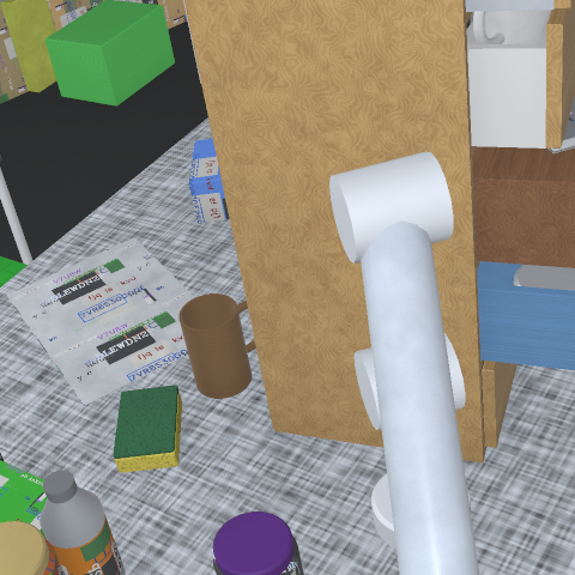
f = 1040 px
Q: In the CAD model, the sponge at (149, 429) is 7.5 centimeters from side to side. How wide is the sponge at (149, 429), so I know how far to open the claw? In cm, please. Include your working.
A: Real size = 7.5 cm (given)
There's nothing to calculate: the width is 7.5 cm.
